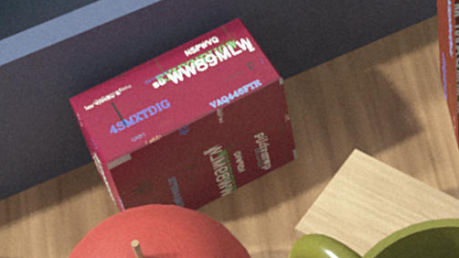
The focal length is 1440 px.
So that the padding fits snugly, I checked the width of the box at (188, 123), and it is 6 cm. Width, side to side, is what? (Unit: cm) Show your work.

Actual span = 6.0 cm (as stated)
So the width is 6.0 cm.
